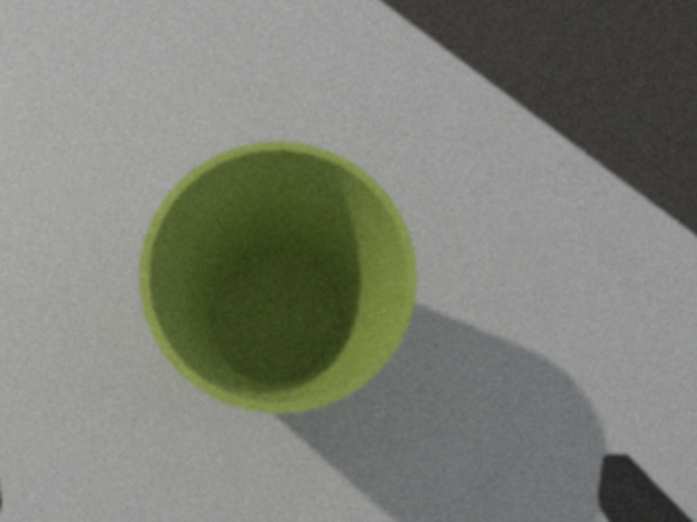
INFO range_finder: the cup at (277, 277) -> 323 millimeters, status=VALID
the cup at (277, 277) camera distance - 323 millimeters
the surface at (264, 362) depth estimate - 314 millimeters
